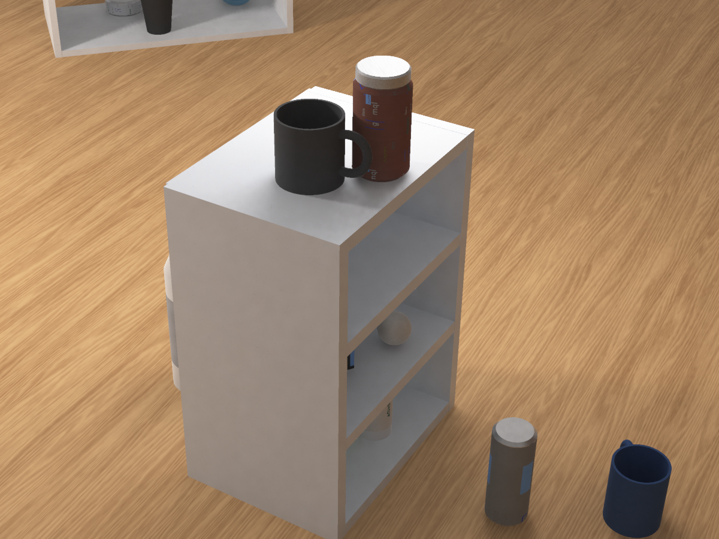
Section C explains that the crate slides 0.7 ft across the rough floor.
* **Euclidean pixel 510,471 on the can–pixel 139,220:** 3 ft
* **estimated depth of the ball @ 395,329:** 5 ft
